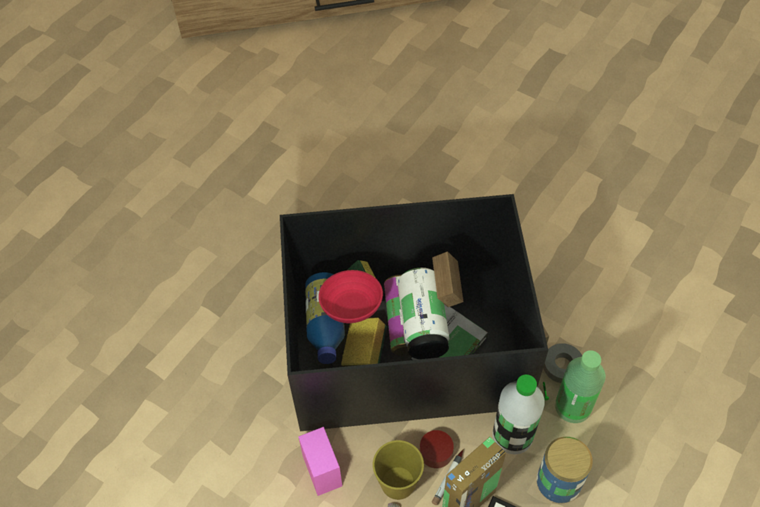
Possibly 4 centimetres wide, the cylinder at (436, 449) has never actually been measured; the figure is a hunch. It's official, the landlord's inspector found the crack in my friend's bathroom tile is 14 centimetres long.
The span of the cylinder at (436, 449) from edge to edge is 6 centimetres.
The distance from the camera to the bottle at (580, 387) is 149 centimetres.
